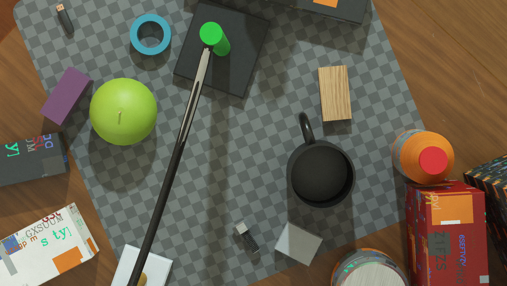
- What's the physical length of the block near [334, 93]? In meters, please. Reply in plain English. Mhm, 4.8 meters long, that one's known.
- 4.8 meters can't be right. It looks like about 0.06 meters.
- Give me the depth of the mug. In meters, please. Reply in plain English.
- Maybe 1.59 meters.
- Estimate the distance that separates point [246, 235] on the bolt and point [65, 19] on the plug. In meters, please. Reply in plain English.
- My estimate is 0.33 meters.
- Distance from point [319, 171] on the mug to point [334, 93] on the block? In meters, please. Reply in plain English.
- Looks like 0.1 meters.
